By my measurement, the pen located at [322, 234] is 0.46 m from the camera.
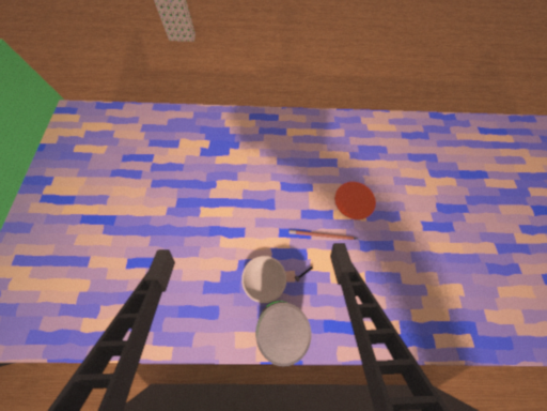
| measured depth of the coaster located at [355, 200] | 0.492 m |
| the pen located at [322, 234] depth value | 0.46 m |
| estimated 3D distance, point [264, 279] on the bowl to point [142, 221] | 0.272 m |
